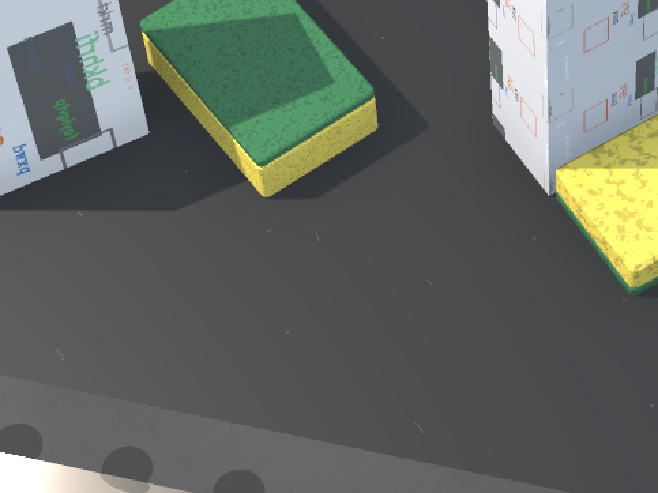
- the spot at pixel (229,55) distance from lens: 4.5 ft
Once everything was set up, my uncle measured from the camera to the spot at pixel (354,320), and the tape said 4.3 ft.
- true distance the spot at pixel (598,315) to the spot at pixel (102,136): 0.8 ft
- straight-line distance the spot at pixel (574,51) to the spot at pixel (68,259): 0.9 ft
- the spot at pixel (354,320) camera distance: 4.3 ft
